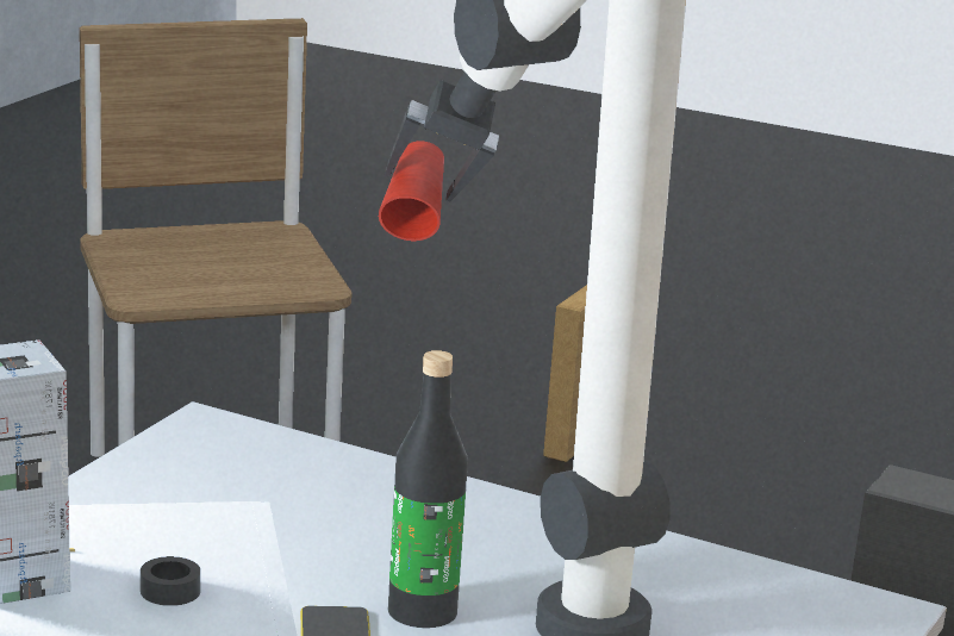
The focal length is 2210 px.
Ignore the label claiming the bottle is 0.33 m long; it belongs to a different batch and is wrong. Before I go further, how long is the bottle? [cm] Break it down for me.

Depth ≈ 233.2 cm
Edges: (422, 627), (438, 350)
Span in pixels = √((438 − 422)² + (627 − 350)²) = 277 px
True span = depth × span in pixels ÷ focal length = 233.2 × 277 ÷ 2210 = 29.2 cm
